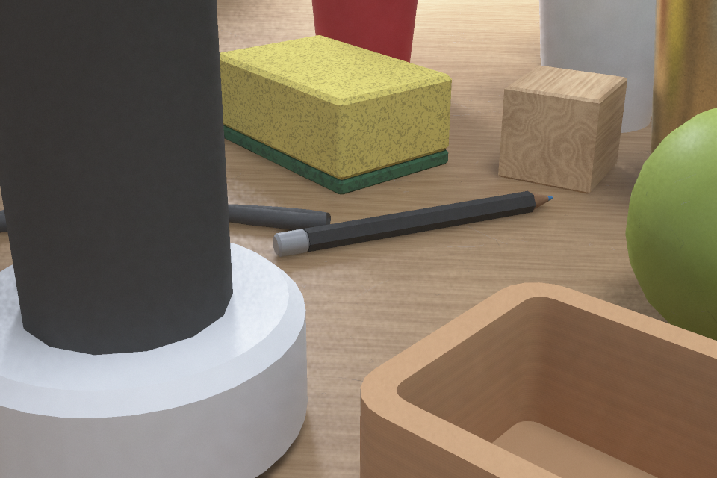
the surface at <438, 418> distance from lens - 18.4 centimetres
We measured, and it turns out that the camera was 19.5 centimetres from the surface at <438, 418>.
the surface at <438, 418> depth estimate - 19.5 centimetres
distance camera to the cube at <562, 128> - 40.5 centimetres
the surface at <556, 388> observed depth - 24.9 centimetres
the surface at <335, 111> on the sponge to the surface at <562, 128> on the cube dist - 9.6 centimetres
